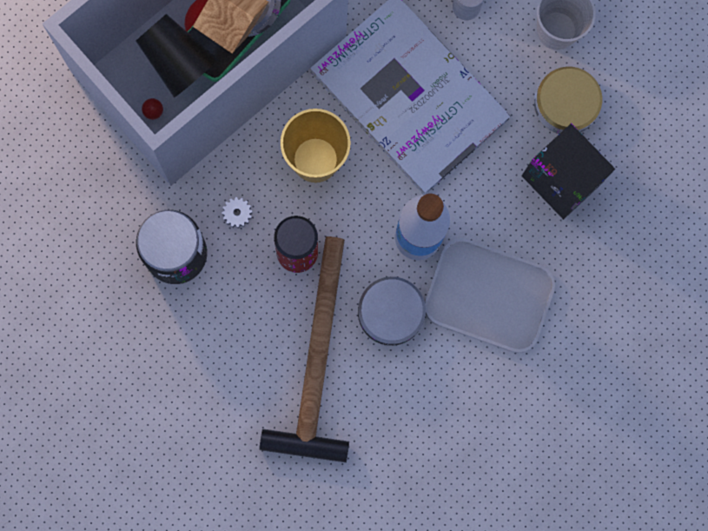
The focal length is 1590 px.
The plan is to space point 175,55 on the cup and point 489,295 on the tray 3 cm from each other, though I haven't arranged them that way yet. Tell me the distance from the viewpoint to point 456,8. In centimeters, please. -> 206 cm
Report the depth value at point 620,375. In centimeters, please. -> 202 cm
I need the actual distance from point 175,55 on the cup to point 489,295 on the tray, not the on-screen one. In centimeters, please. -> 50 cm
